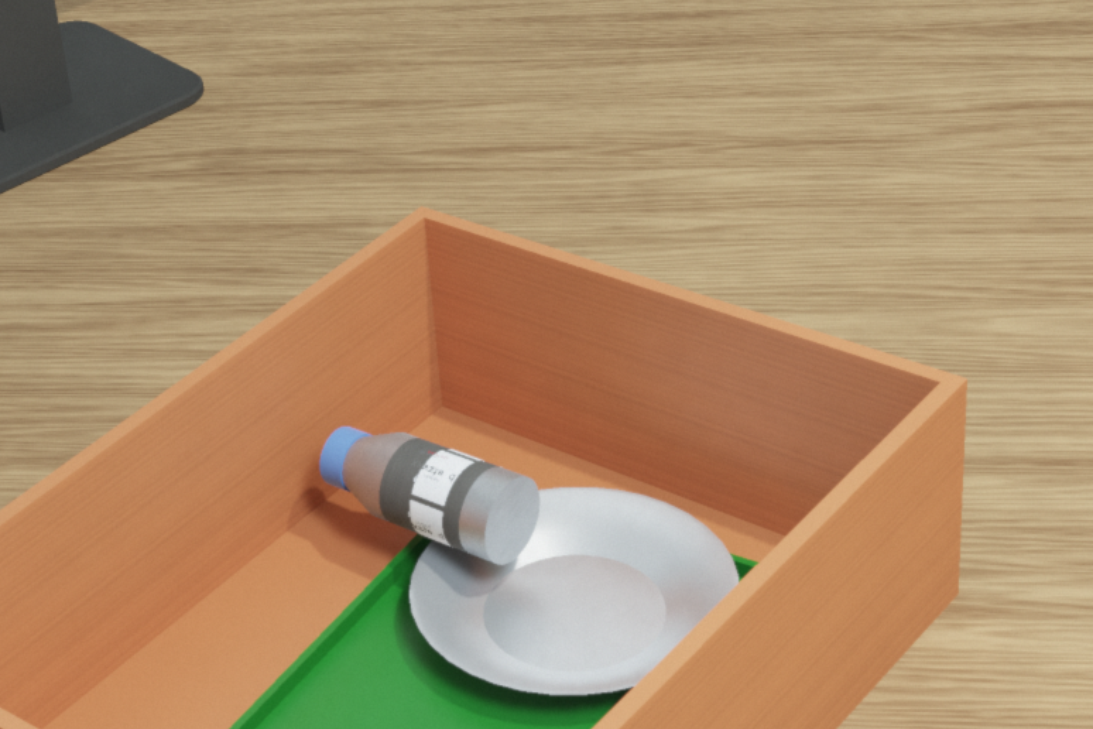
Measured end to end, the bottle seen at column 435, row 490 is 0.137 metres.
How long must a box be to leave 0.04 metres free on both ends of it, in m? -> 0.217 metres
